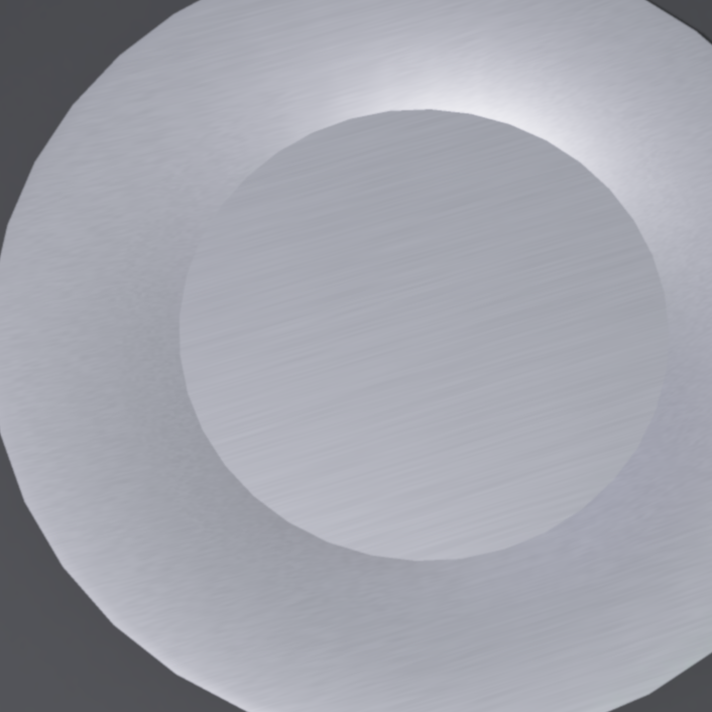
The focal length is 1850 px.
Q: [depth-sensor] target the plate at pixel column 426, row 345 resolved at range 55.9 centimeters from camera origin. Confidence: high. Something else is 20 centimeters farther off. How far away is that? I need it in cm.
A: 75.9
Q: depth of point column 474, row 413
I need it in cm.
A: 55.1
